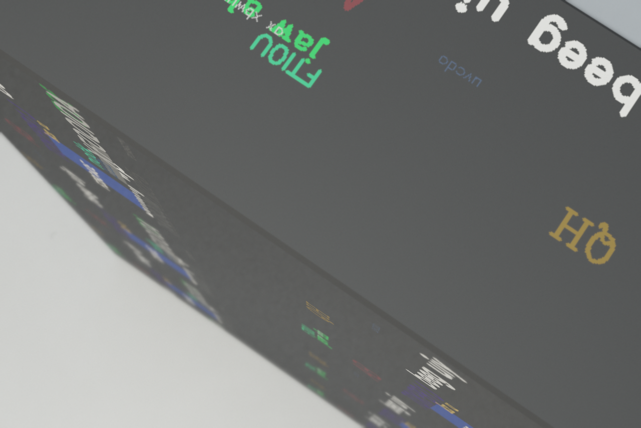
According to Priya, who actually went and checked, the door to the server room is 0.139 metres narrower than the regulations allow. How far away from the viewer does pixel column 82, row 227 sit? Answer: 0.464 metres.
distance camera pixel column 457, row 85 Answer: 0.173 metres.
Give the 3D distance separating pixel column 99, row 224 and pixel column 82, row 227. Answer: 0.103 metres.
